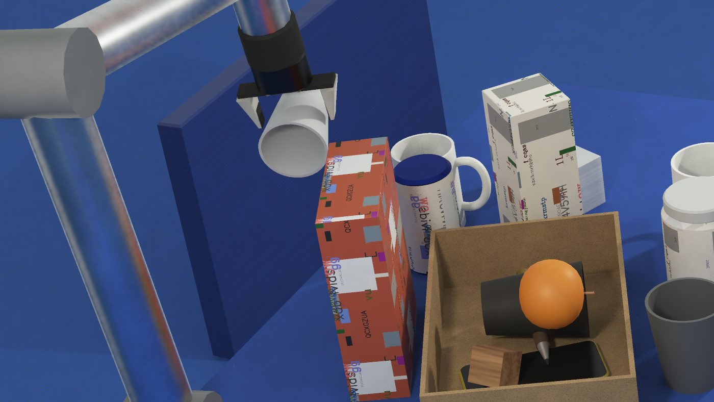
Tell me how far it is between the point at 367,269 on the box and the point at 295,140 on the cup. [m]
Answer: 0.29
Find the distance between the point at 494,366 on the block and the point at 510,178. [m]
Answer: 0.28
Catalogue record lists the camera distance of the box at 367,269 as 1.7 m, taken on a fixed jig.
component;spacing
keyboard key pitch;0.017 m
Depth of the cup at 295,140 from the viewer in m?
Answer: 1.95
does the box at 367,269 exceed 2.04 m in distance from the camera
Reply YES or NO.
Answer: NO.
